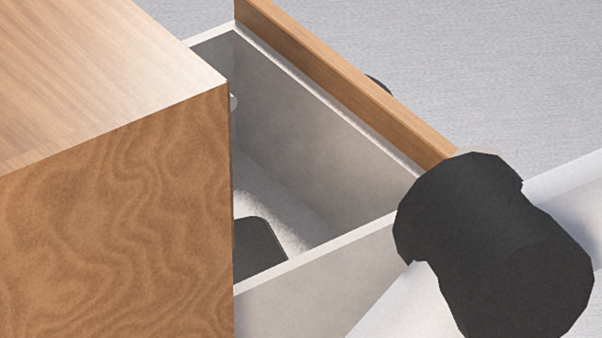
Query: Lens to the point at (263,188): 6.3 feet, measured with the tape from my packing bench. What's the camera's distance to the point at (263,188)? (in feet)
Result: 6.3 feet.
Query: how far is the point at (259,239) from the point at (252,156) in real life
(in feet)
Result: Straight line: 0.3 feet.
